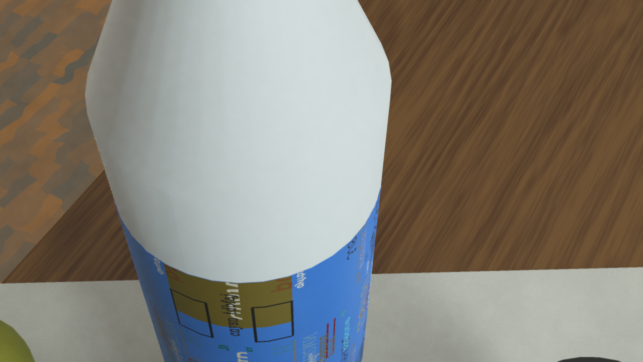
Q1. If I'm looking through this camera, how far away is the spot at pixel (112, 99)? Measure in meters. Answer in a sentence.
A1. The depth is 0.2 metres.

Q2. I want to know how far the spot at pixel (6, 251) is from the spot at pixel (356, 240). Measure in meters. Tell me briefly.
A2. Somewhere around 1.381 metres.

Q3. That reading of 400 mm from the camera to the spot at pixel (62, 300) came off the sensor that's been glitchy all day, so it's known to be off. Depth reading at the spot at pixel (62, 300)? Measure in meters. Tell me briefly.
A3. 0.393 metres.

